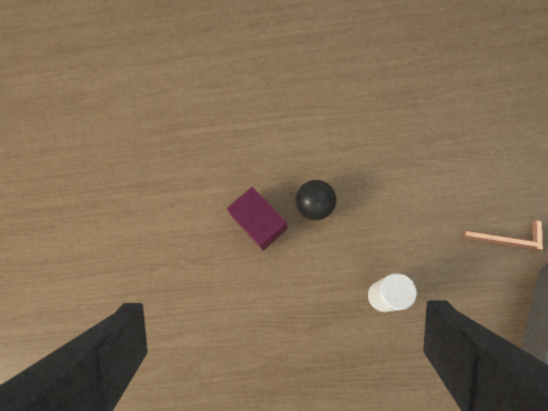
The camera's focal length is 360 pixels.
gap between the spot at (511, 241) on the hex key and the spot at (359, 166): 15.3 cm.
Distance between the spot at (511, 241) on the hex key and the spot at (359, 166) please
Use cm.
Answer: 15.3 cm
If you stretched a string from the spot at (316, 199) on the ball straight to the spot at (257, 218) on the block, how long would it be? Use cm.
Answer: around 5.6 cm
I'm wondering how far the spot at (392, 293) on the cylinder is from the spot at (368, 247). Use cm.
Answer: around 7.2 cm
